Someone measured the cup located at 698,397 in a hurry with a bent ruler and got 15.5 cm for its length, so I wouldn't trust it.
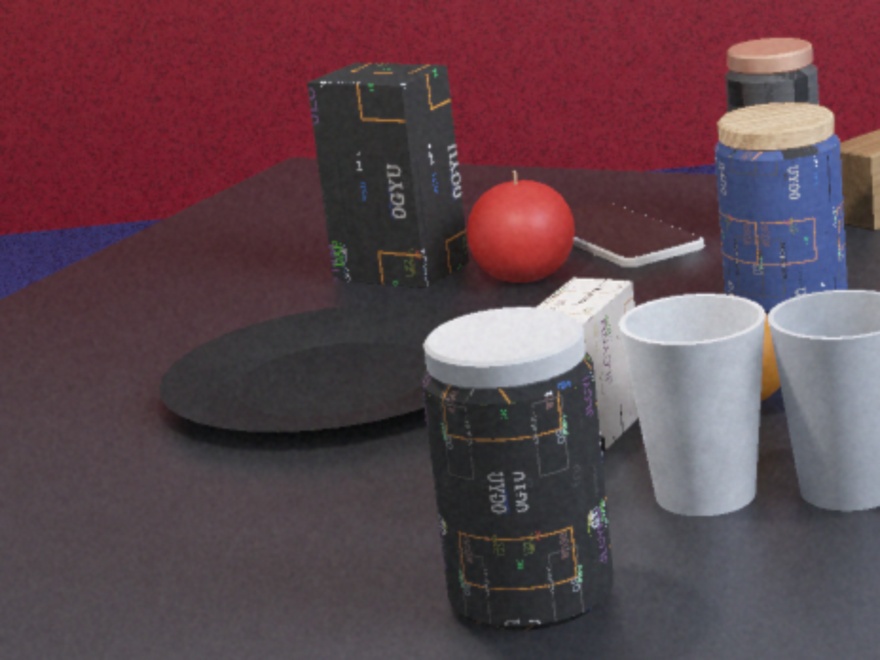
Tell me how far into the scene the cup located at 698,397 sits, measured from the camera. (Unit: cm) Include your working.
Real size ≈ 12.6 cm
Edge pixels: (692, 294), (692, 514)
Size in pixels = 514 - 294 = 220 px
Focal length ≈ 2010 px
Depth = focal length * real size / size in pixels = 2010 * 12.6 / 220 = 115.1 cm
